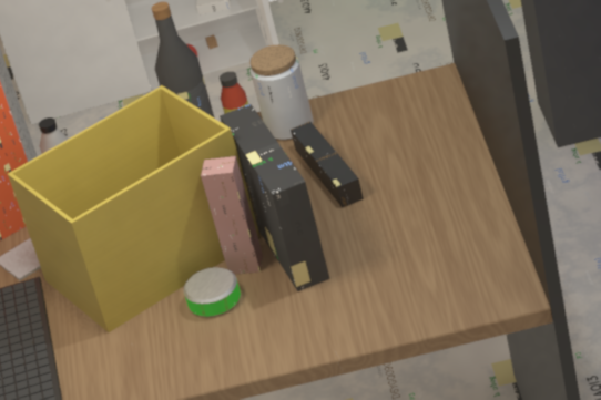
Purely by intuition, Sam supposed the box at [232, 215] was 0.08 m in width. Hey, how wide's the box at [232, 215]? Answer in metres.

The box at [232, 215] measures 0.06 m across.

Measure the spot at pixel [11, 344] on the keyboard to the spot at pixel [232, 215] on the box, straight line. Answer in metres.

The distance from the spot at pixel [11, 344] on the keyboard to the spot at pixel [232, 215] on the box is 0.4 m.

